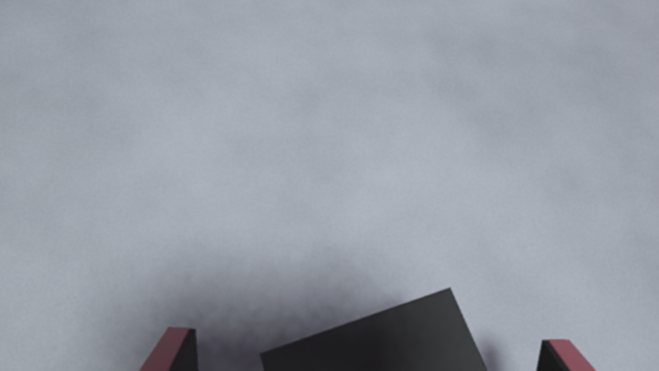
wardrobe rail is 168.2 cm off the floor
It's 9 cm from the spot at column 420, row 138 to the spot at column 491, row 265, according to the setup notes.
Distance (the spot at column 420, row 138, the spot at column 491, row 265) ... 9 cm
